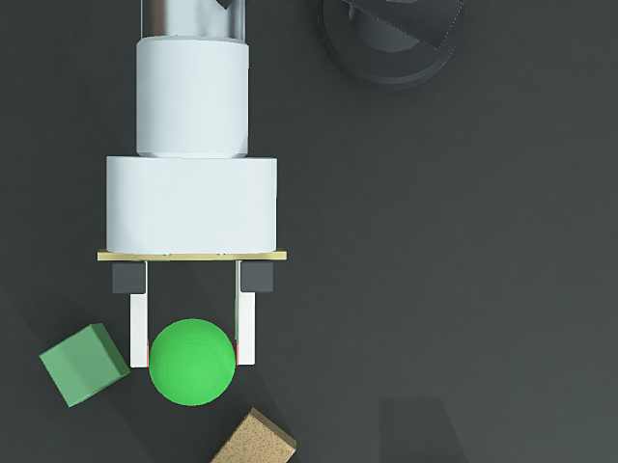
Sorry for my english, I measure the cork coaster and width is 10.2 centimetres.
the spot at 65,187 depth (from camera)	82 centimetres
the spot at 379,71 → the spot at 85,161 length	24.1 centimetres
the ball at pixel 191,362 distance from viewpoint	65.7 centimetres
